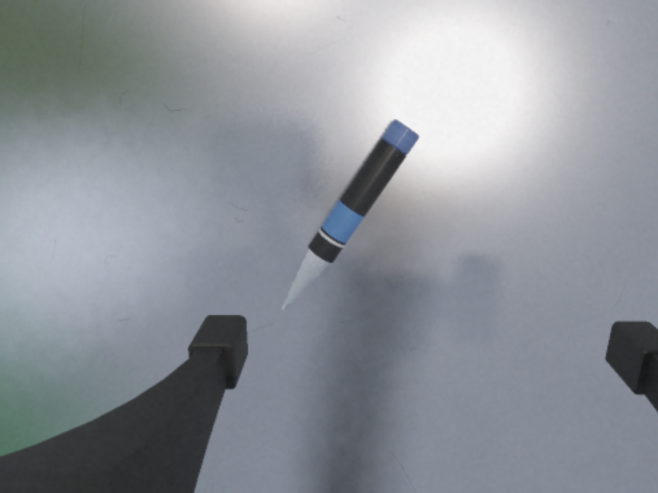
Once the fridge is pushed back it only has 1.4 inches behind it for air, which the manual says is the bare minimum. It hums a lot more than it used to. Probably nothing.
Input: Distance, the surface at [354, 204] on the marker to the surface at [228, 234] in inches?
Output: 2.8
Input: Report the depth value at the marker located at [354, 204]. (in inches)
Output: 9.7
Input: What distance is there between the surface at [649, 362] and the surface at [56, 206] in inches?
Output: 10.8
